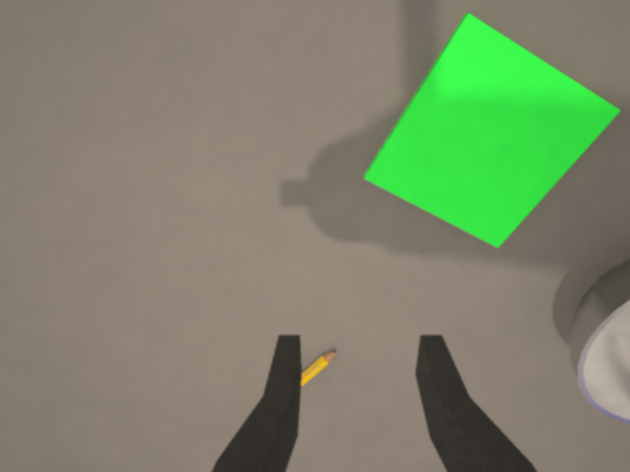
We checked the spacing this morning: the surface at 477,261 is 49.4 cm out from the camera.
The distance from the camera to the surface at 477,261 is 49.4 cm.
